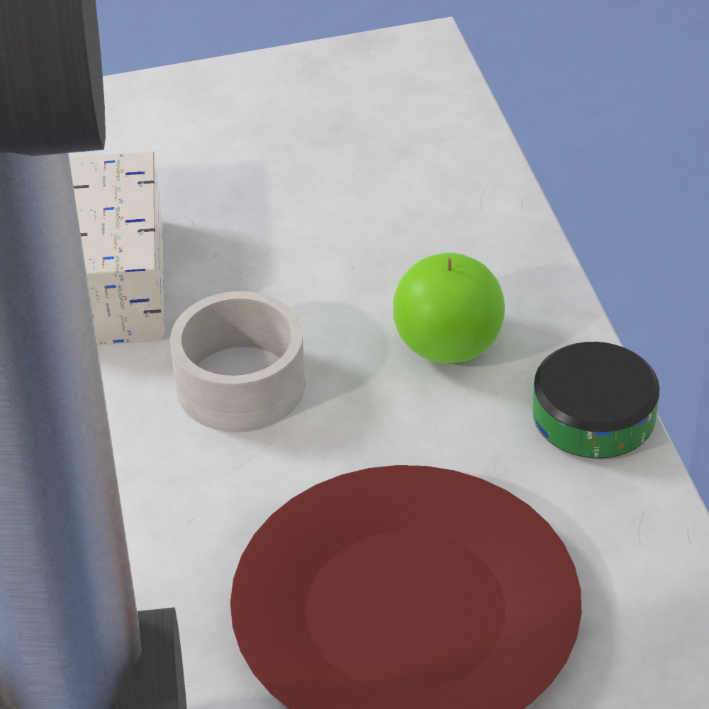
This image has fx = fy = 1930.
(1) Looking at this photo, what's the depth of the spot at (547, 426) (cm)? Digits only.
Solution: 130.3
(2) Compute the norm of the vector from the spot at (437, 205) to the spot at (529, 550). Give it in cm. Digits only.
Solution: 35.8
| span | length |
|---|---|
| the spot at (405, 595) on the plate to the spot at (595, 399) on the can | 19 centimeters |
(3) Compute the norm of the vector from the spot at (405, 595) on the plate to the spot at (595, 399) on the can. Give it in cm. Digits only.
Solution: 19
